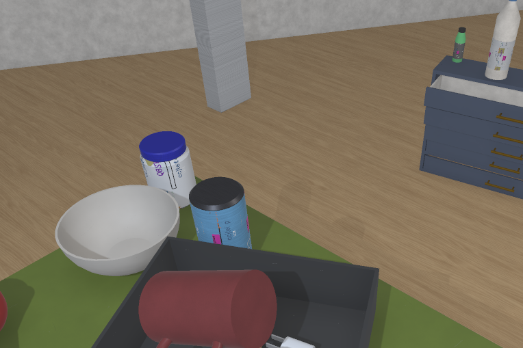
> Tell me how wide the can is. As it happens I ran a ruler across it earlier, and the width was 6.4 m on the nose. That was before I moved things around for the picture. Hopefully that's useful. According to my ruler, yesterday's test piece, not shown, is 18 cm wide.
Roughly 6.4 cm. The 6.4 m figure must have the wrong number or unit.
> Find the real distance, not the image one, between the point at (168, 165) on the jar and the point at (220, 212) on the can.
Roughly 18.1 cm
